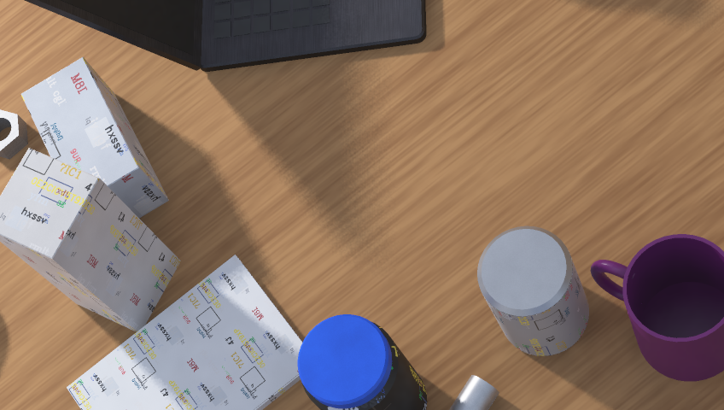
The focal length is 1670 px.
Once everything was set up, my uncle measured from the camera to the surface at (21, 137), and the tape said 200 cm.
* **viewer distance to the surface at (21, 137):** 200 cm
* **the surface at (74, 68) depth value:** 192 cm
